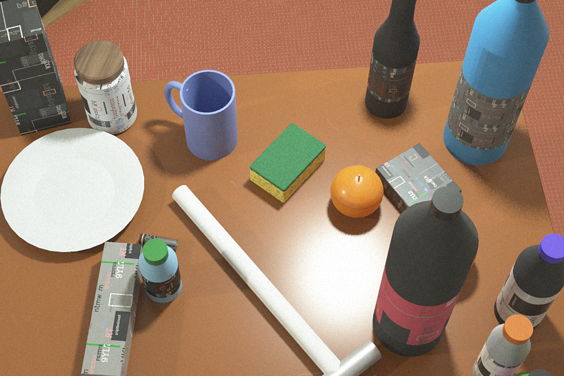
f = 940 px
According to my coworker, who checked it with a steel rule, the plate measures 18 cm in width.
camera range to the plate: 118.9 cm.
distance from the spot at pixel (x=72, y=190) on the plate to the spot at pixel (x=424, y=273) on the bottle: 49.7 cm.
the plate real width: 18 cm.
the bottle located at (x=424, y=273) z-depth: 88.1 cm.
